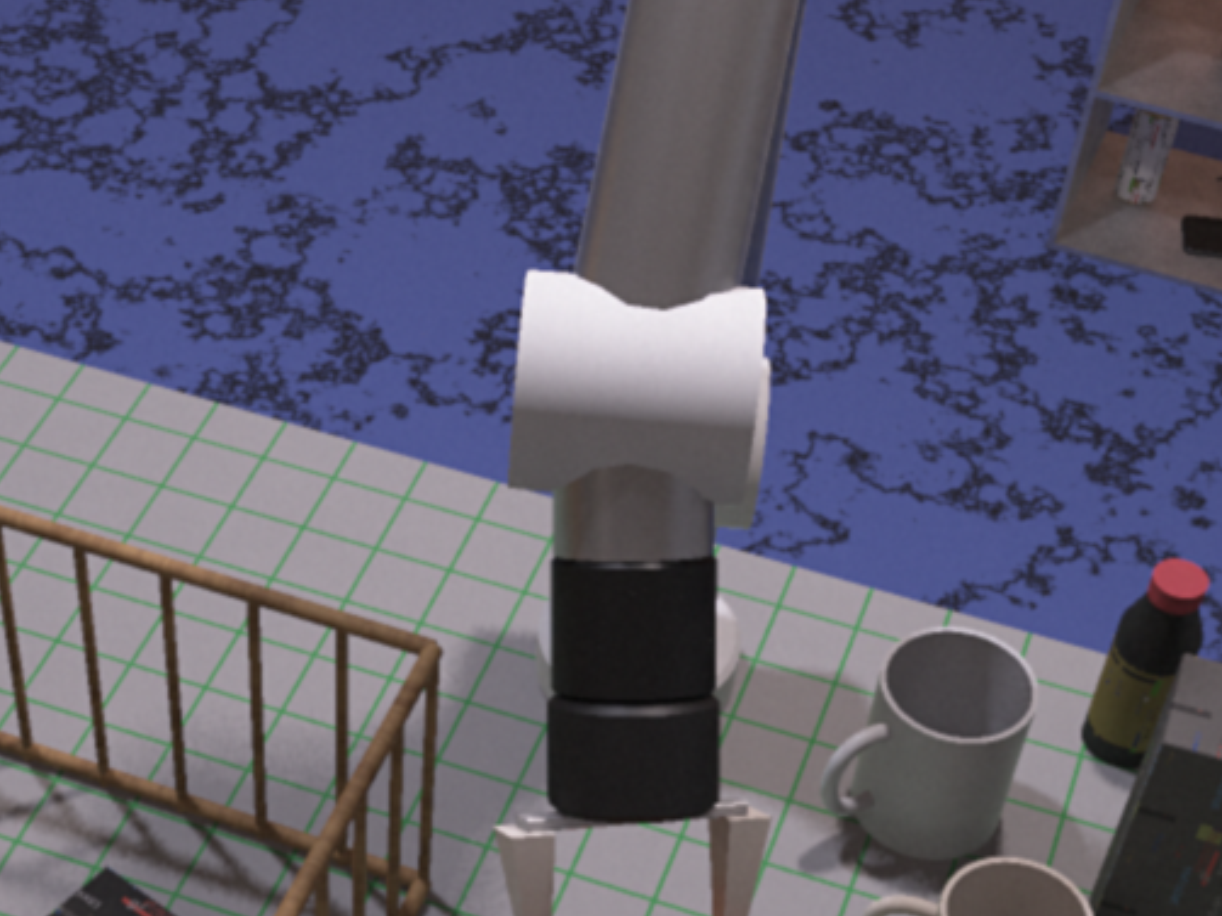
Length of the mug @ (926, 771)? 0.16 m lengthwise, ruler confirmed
0.16 m
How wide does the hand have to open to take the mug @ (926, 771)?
0.11 m
